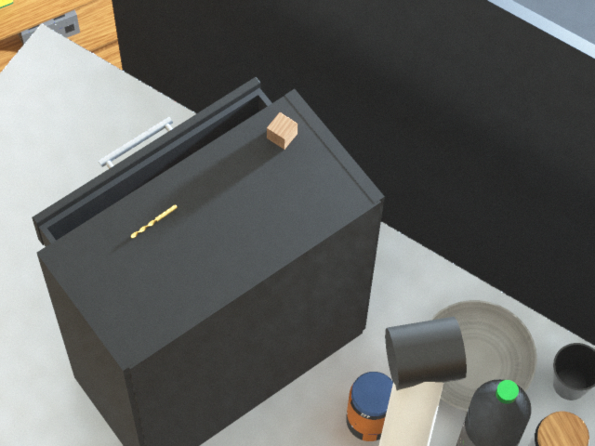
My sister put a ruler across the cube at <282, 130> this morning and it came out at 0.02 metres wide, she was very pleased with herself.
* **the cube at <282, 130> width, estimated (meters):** 0.02
